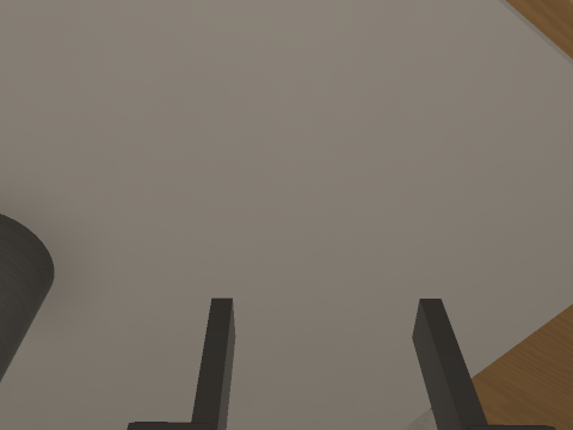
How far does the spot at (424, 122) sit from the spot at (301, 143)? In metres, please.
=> 0.06 metres
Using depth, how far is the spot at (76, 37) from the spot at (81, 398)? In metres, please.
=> 0.255 metres
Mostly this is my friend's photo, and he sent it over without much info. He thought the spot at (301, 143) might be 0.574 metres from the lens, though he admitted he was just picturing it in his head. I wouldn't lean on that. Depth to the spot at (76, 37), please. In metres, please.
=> 0.224 metres
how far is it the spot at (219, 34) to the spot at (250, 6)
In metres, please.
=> 0.018 metres
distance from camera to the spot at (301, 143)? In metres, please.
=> 0.256 metres
